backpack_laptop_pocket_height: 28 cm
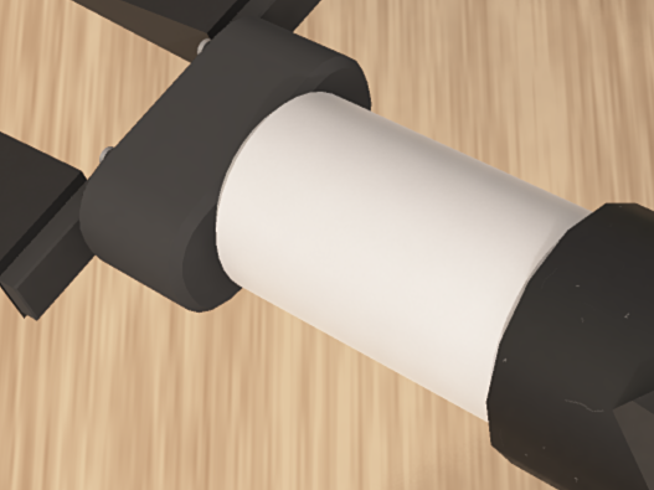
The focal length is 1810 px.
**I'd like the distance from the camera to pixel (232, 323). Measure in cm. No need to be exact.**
Roughly 56 cm

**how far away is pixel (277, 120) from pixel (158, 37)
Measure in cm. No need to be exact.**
Roughly 7 cm

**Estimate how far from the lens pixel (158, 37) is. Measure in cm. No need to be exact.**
Roughly 43 cm

